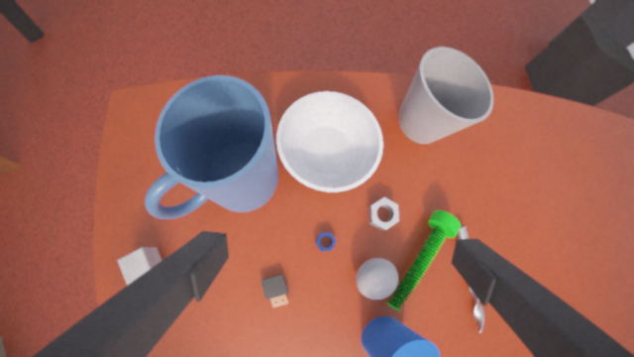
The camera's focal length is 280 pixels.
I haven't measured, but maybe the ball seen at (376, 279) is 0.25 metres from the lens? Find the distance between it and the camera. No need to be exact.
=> about 0.21 metres
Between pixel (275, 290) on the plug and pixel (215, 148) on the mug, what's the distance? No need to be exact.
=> about 0.14 metres
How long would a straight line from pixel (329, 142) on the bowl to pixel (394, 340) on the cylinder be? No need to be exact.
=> about 0.18 metres
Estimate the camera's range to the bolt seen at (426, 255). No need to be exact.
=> about 0.23 metres
